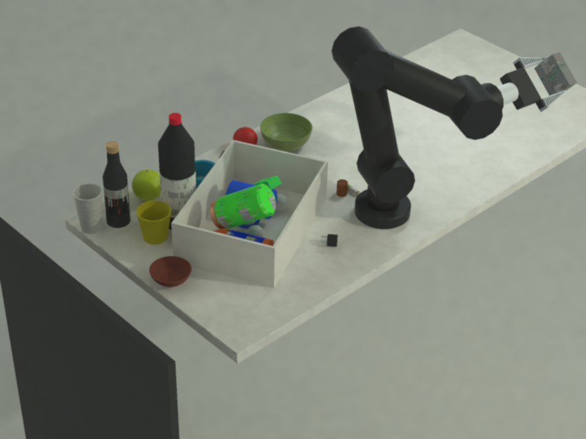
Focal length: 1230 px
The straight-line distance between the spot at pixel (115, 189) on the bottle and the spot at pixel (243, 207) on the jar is 1.1ft.
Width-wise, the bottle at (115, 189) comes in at 0.2ft.
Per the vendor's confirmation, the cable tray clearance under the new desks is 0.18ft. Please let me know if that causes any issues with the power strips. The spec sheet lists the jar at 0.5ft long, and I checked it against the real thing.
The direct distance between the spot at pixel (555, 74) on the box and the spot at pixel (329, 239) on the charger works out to 2.1ft.
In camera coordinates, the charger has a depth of 9.3ft.
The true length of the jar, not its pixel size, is 0.5ft.
